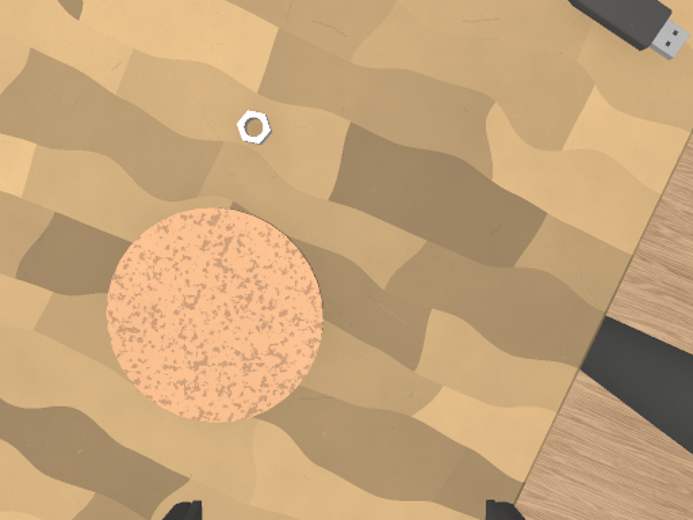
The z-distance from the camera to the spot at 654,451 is 115.4 cm.
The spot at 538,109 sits 25.8 cm from the camera.
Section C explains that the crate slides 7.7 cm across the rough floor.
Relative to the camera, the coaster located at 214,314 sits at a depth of 26.5 cm.
